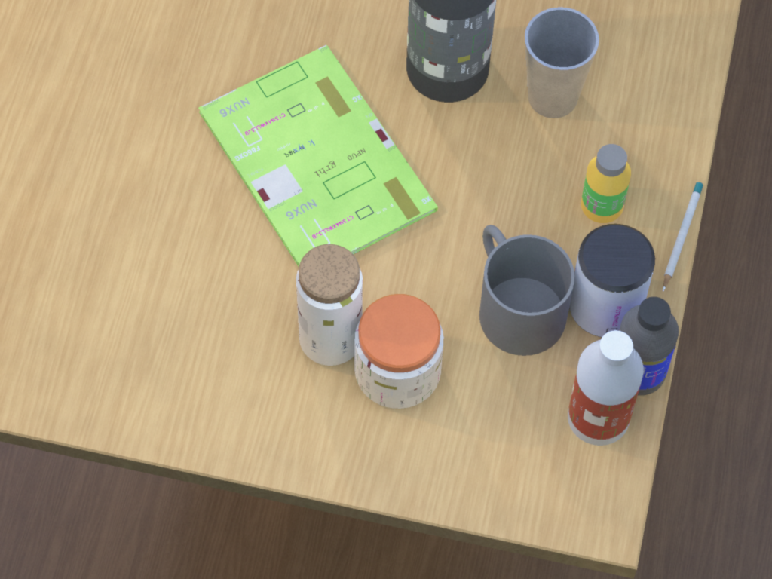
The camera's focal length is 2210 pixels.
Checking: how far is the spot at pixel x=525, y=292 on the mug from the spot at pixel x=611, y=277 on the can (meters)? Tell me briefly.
Straight line: 0.13 m.
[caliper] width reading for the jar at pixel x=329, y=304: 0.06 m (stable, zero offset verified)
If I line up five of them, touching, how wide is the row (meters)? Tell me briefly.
Going by the figure you gave, it's 0.3 m.
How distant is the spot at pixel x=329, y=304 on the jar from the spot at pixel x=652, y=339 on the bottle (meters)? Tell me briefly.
Straight line: 0.3 m.
